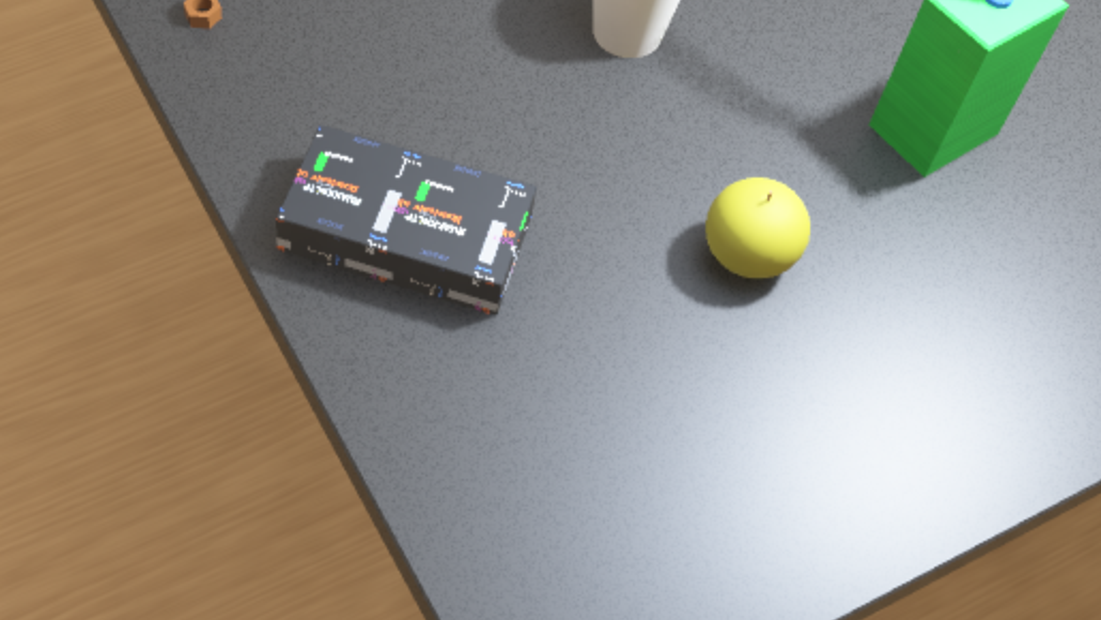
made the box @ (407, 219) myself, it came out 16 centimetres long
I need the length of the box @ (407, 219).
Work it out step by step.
True size: about 16.0 cm (your figure)
Answer: 16.0 cm
